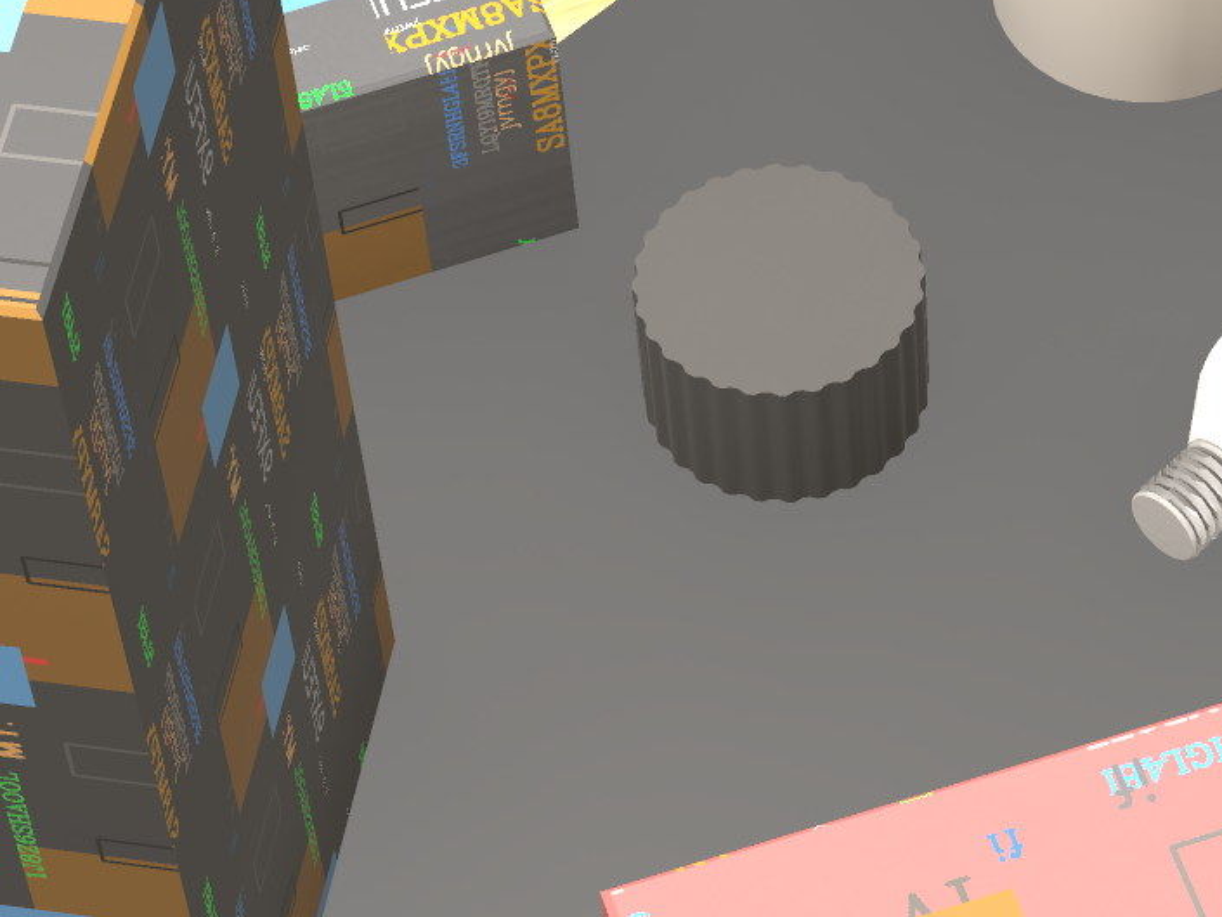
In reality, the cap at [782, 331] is 40 mm wide.
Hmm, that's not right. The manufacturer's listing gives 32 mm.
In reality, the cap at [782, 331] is 32 mm wide.
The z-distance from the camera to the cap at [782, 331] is 614 mm.
